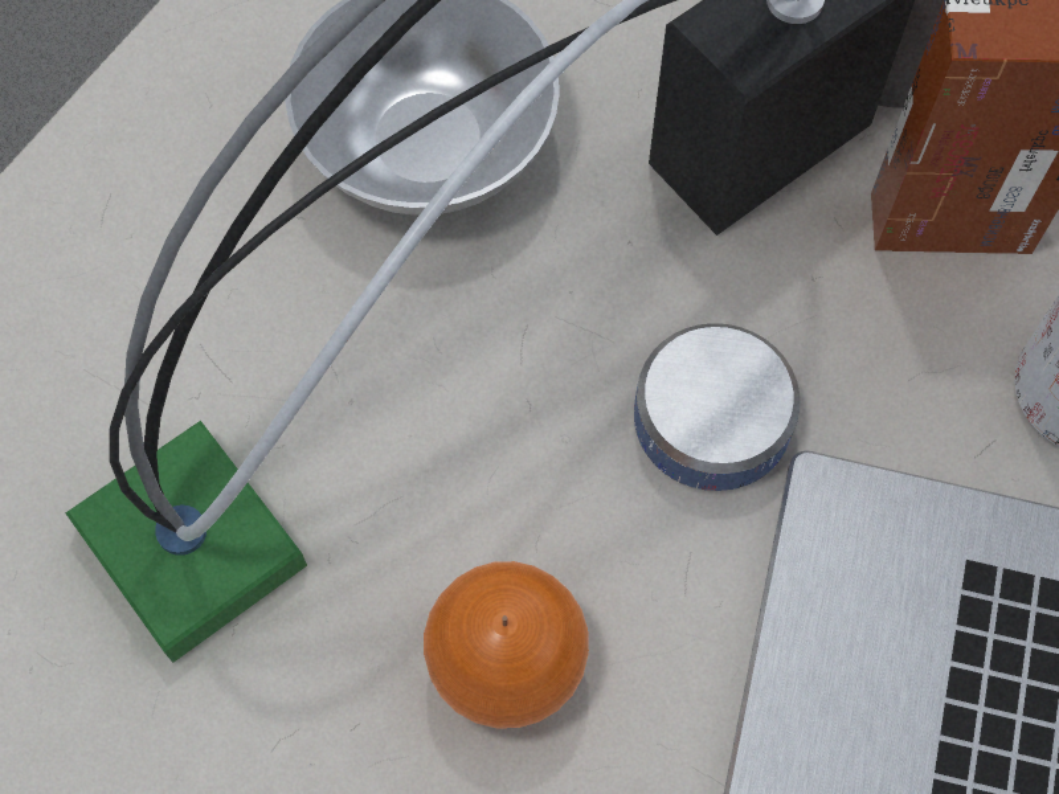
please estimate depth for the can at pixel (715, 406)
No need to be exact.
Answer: I'd estimate 84 centimetres.
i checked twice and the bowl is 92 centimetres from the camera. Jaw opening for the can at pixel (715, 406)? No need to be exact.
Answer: 8 centimetres wide.
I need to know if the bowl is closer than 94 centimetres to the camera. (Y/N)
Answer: Y.
